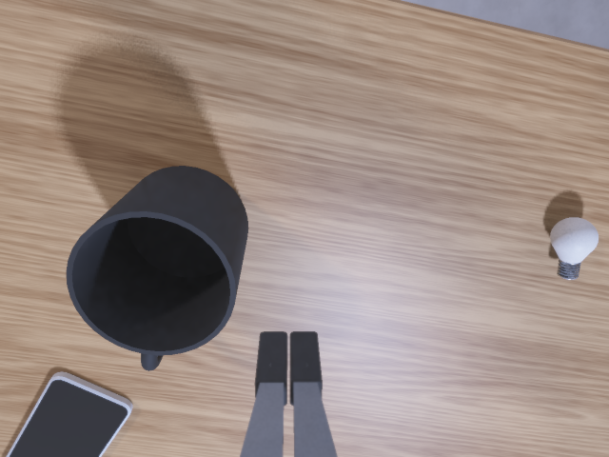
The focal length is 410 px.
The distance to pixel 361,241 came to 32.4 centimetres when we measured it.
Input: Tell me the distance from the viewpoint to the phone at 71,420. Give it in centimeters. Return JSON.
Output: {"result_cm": 37.3}
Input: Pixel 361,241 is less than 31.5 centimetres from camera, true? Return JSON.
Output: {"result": false}
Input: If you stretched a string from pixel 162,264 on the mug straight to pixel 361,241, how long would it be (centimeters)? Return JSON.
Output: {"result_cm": 15.6}
